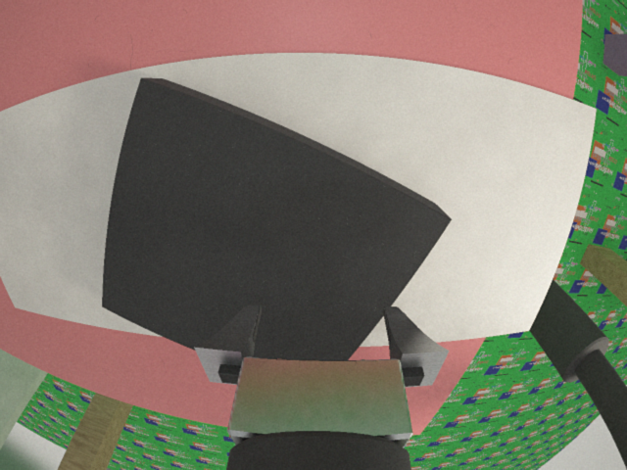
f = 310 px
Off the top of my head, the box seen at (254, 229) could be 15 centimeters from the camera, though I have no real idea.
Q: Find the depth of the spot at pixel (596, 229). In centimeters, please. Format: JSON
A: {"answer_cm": 120.4}
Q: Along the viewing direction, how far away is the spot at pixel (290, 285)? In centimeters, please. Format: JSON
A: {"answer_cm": 20.1}
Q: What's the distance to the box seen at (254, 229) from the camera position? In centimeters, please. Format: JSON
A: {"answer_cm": 18.3}
